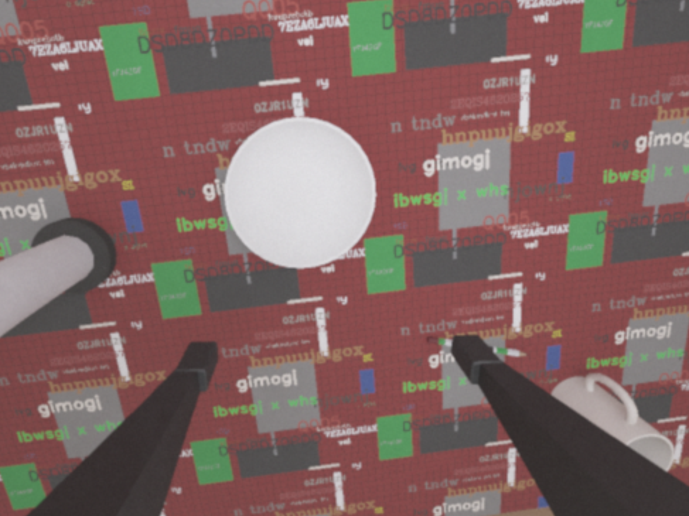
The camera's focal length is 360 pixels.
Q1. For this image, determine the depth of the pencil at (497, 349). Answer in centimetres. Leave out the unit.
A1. 53.3

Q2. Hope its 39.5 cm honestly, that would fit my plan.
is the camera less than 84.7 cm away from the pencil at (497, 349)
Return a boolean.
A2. true

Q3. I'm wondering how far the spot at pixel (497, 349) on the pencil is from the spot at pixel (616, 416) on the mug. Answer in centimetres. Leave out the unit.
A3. 14.8

